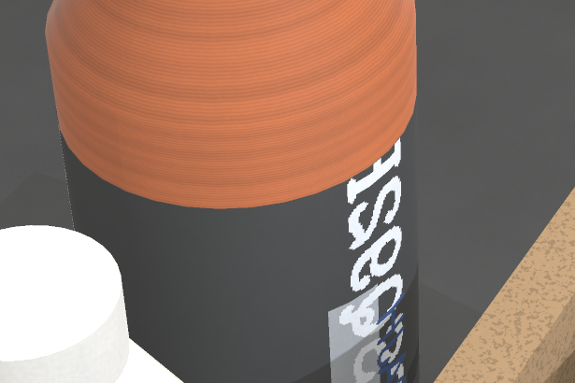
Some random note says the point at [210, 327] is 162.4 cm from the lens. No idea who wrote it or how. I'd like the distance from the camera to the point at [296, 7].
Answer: The depth is 33.5 cm.
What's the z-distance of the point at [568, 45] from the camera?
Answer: I'd say 55.7 cm.
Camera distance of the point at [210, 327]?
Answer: The camera is 36.5 cm from the point at [210, 327].
